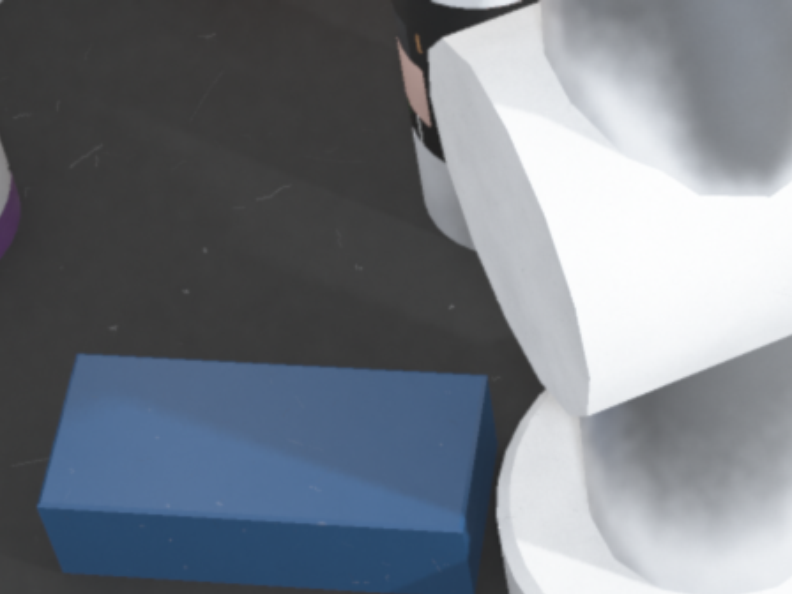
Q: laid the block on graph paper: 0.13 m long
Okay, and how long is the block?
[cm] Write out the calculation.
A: Physical span ~ 13.0 cm (from the question)
There's nothing to calculate: the length is 13.0 cm.
